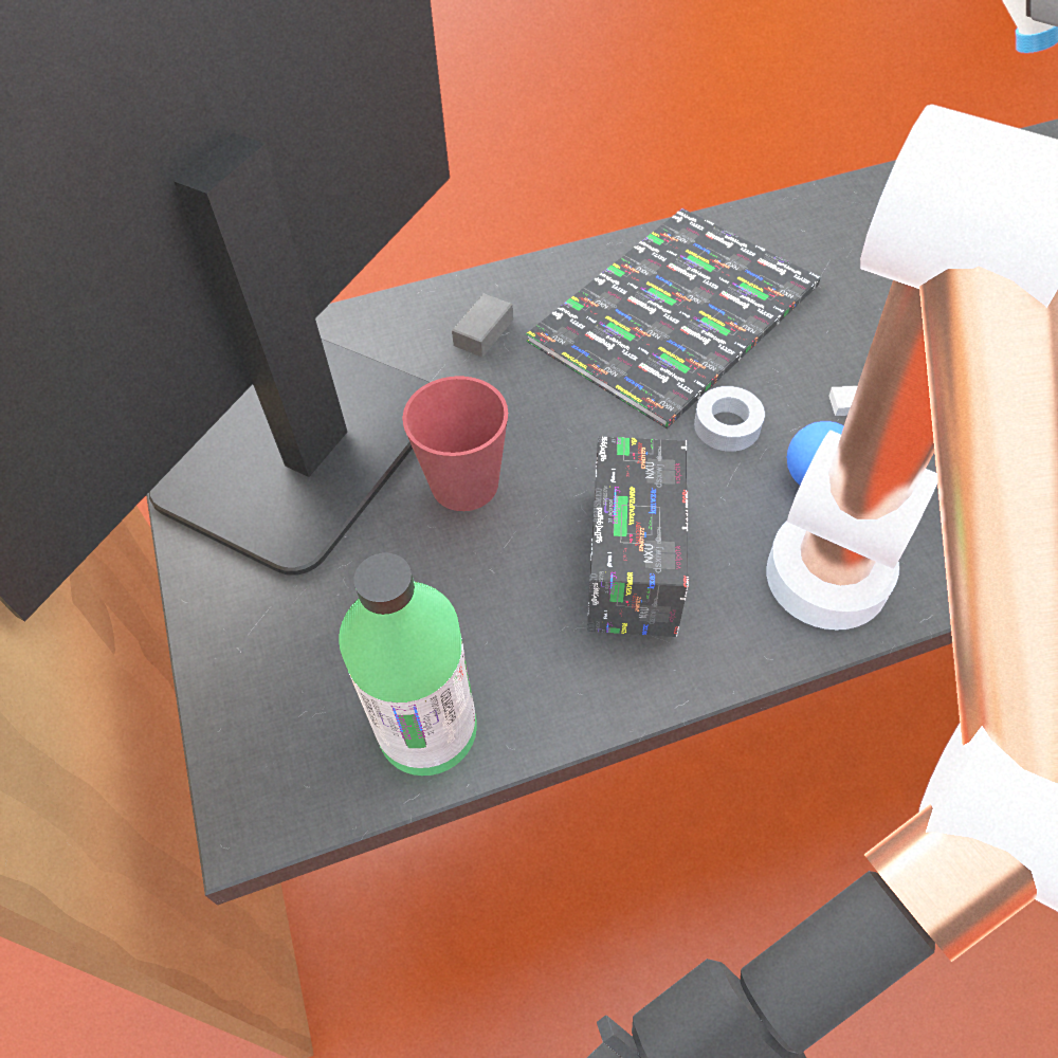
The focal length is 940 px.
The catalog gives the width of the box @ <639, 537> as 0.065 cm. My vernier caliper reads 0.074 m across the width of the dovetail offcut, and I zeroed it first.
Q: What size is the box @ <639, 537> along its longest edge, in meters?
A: 0.145 m.
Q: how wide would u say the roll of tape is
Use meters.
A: 0.054 m.
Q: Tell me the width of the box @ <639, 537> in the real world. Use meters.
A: It looks closer to 0.065 m, so I'd double-check that 0.065 cm.
